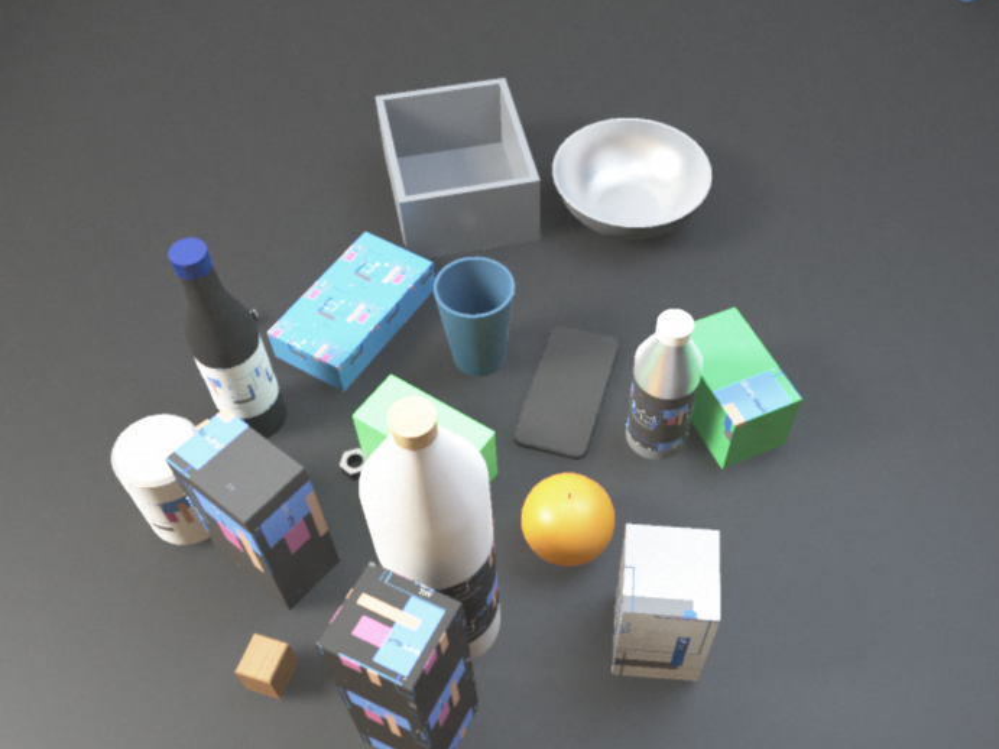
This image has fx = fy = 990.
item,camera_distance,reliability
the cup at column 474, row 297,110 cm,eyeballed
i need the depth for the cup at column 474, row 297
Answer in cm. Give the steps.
Actual span ≈ 11.7 cm
Endpoints: (474, 258), (474, 375)
Apparent span = 375 - 258 = 117 px
Distance = focal length · actual span / apparent span = 990 · 11.7 / 117 = 99.0 cm
